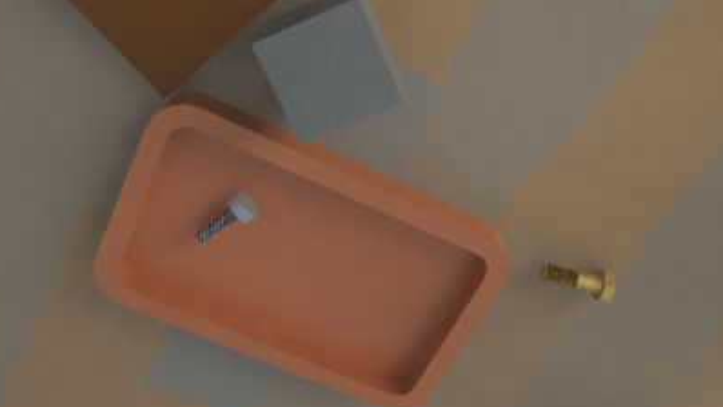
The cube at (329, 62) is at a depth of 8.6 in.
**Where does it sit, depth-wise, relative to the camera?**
8.6 in, going by the figure you gave.

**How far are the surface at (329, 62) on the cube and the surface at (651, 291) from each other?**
Straight line: 6.4 in.

